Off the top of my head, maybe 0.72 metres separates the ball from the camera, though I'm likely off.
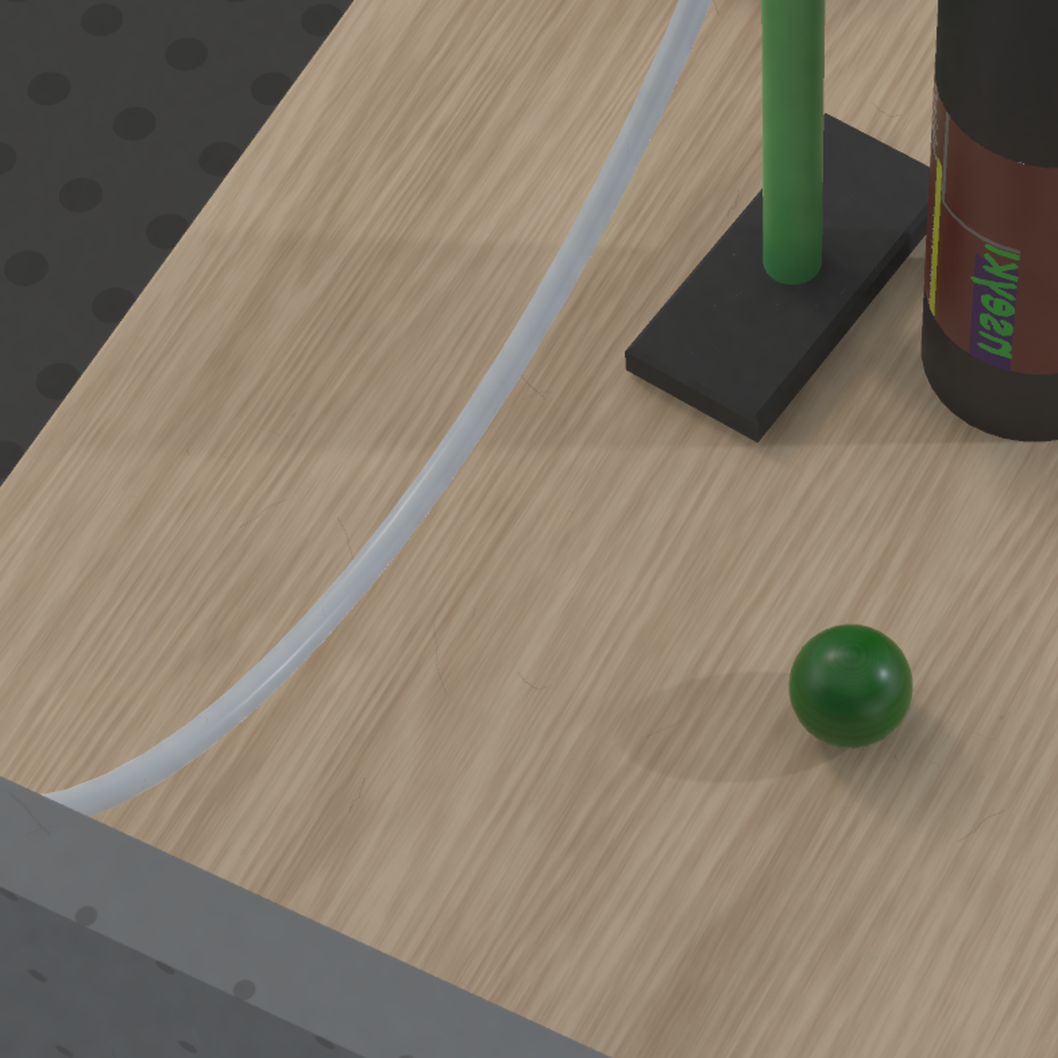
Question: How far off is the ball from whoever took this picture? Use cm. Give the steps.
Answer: Actual size ≈ 3.8 cm
Edges: (790, 686), (911, 686)
Size in pixels = 911 - 790 = 121 px
Focal length ≈ 3970 px
Depth = focal length · actual size / size in pixels = 3970 · 3.8 / 121 = 124.7 cm
